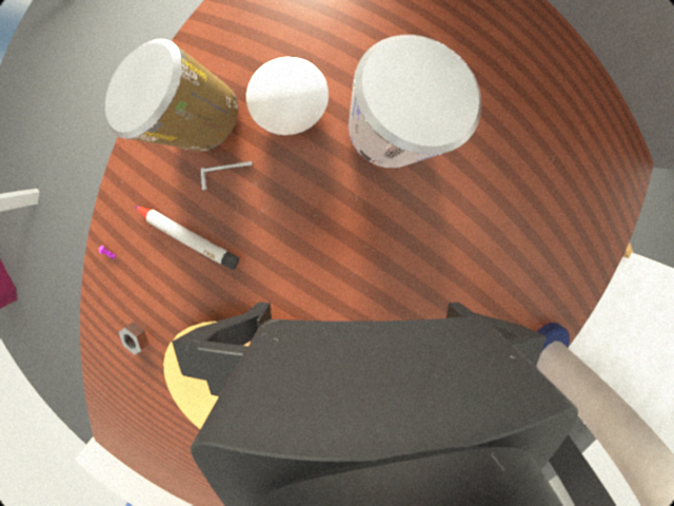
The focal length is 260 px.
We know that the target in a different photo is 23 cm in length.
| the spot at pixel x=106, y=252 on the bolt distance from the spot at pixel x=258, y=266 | 22.3 cm |
